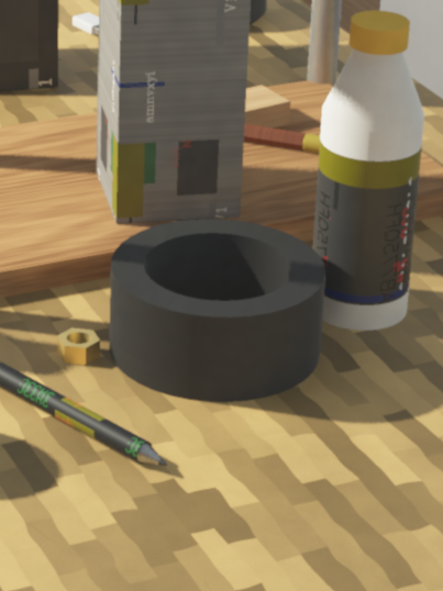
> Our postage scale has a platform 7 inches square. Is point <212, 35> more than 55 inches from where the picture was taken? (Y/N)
N
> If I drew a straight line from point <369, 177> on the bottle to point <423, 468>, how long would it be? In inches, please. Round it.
6 inches
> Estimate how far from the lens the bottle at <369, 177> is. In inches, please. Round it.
42 inches
